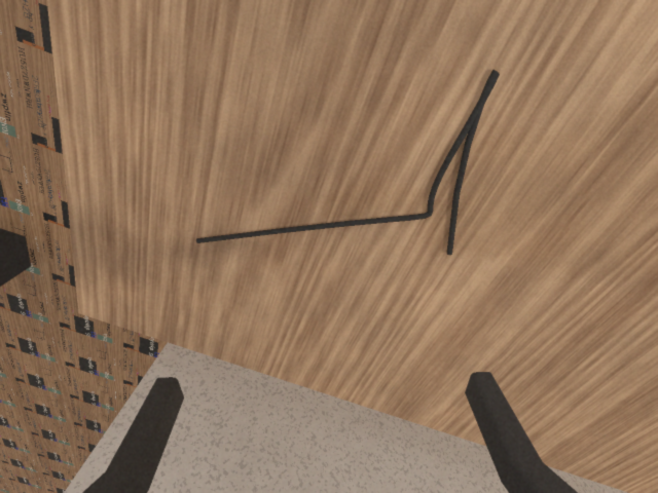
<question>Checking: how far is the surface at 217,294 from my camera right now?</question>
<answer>273 mm</answer>
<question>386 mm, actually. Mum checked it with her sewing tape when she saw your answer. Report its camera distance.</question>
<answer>386 mm</answer>
